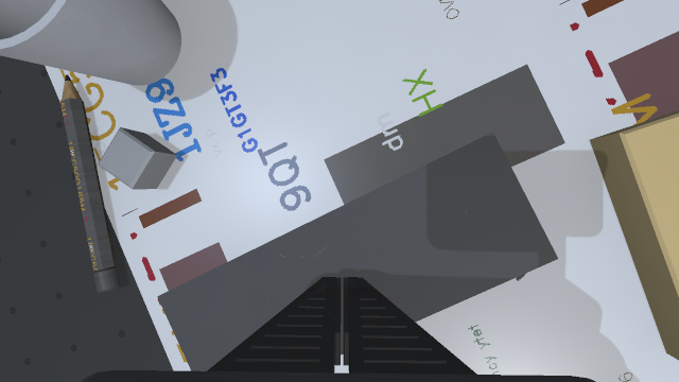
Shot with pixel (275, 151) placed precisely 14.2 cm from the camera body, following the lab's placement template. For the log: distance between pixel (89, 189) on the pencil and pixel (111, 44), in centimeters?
It comes to 6.3 cm.

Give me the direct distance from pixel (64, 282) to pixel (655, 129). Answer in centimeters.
I get 22.7 cm.

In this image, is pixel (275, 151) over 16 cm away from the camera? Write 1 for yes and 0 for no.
0

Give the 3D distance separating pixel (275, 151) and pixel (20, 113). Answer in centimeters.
11.5 cm

